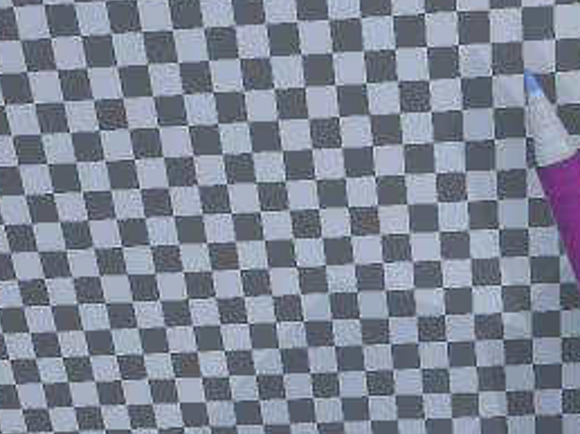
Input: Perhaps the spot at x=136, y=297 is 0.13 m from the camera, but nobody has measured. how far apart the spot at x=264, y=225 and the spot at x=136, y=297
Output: roughly 0.046 m
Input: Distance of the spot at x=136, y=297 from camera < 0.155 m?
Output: no
